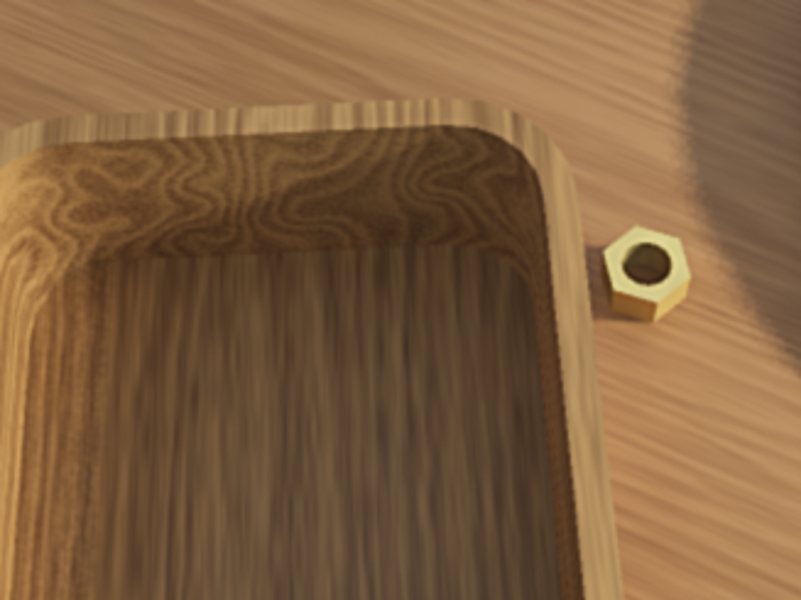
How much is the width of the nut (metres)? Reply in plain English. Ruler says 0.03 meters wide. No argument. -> 0.03 meters wide.
